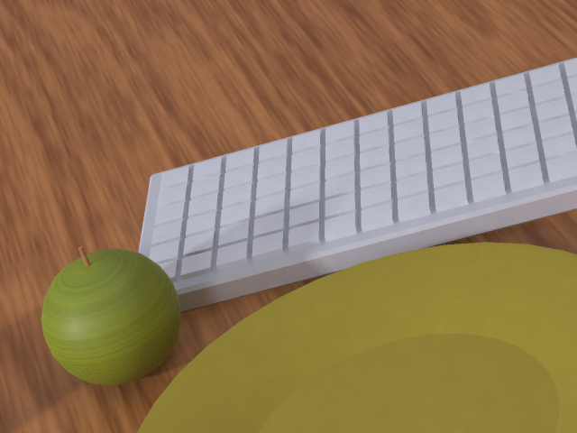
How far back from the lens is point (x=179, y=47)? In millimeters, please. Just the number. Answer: 1233
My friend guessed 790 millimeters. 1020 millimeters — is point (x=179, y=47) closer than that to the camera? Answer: No
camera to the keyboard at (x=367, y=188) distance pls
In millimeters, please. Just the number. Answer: 975
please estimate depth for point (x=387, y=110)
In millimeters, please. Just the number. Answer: 1042
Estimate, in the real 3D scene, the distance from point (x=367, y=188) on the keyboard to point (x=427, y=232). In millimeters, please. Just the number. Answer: 56
